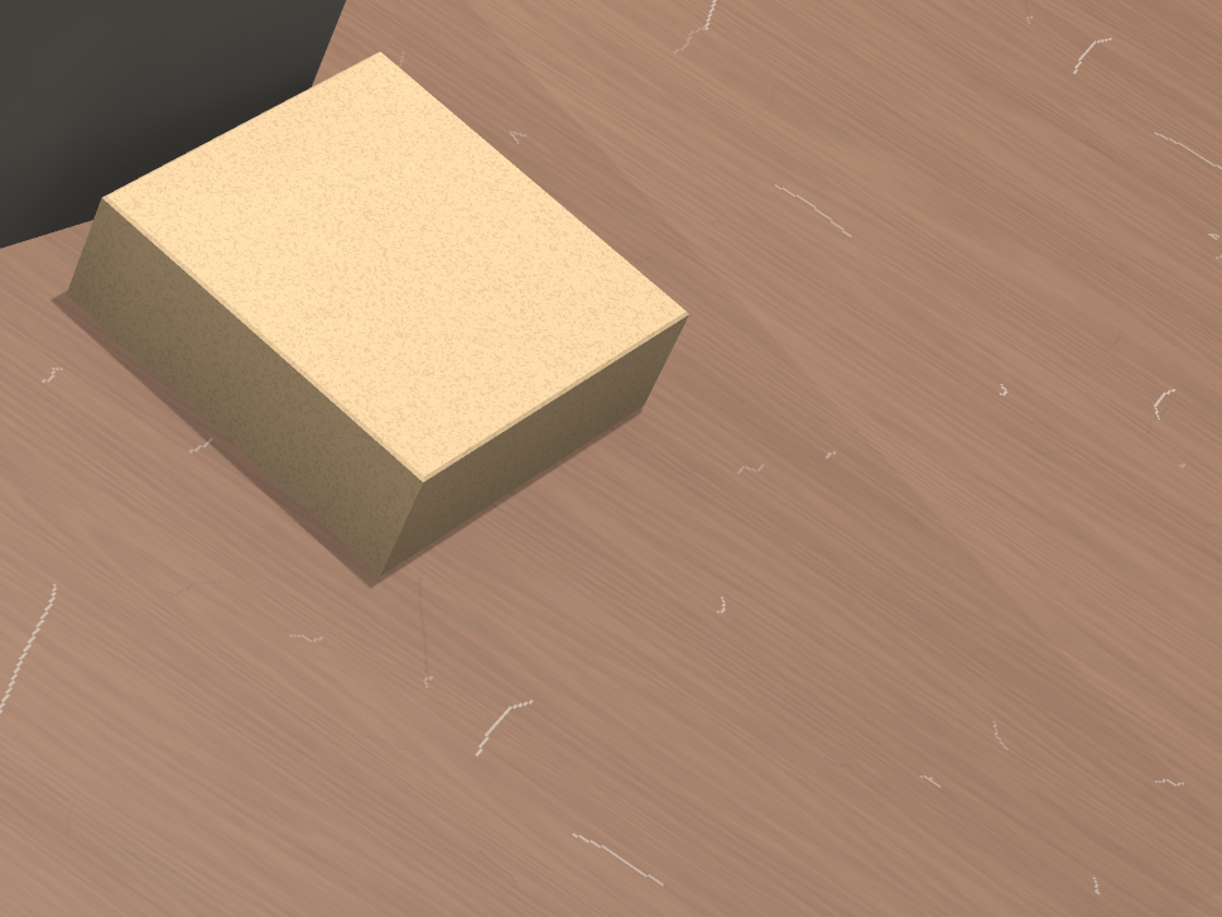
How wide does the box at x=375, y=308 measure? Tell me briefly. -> I'd estimate 11.6 centimeters.
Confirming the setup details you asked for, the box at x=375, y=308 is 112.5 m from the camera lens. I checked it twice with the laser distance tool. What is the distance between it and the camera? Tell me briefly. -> Roughly 112.5 centimeters. The 112.5 m figure must have the wrong number or unit.
